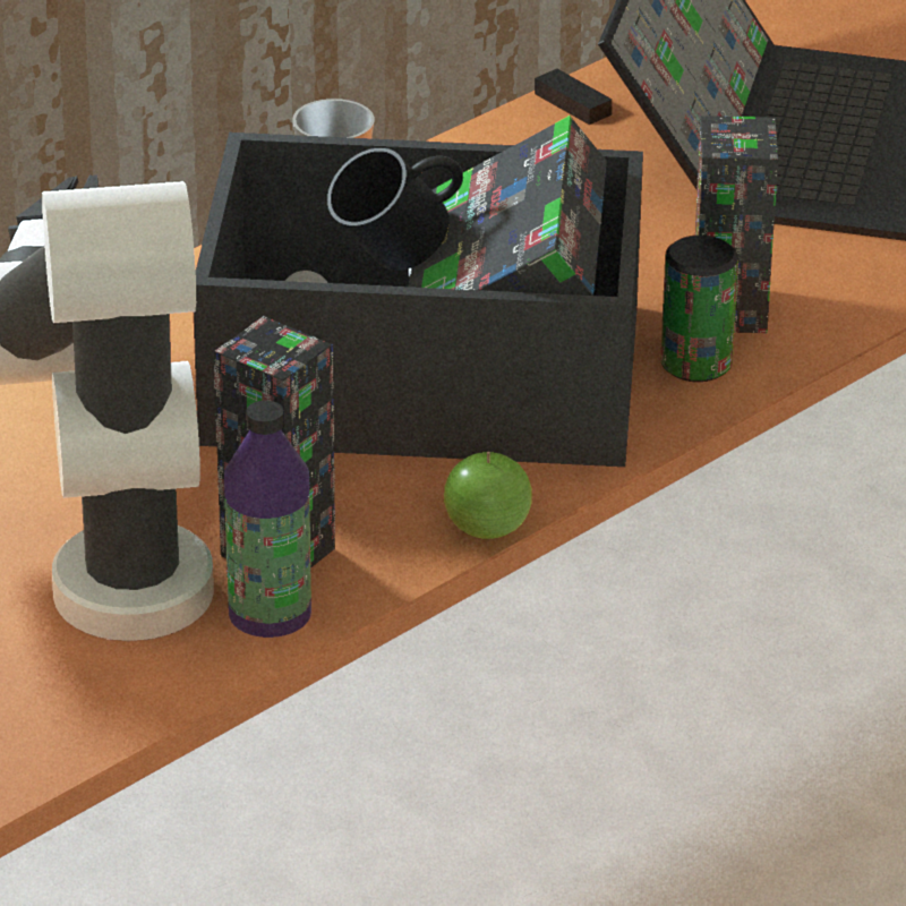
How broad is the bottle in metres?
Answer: 0.07m.
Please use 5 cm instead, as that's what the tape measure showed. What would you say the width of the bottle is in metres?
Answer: 0.05m.
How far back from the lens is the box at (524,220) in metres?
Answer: 2.51m.
